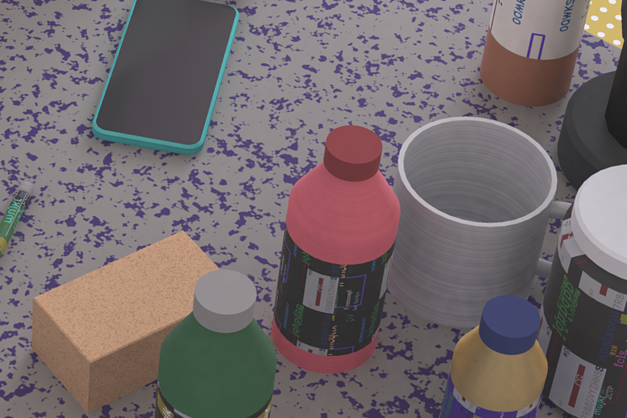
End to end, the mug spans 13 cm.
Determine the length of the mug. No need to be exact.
It's 13 cm long.

